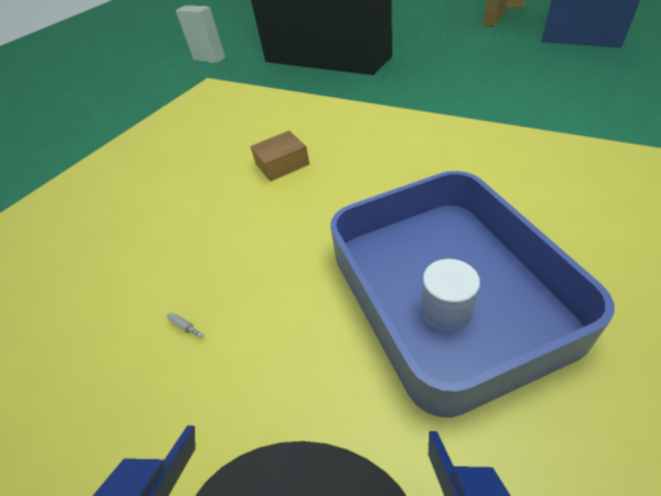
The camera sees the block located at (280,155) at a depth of 40 centimetres.
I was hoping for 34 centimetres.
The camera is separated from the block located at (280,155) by 40 centimetres.
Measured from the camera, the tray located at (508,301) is 28 centimetres away.
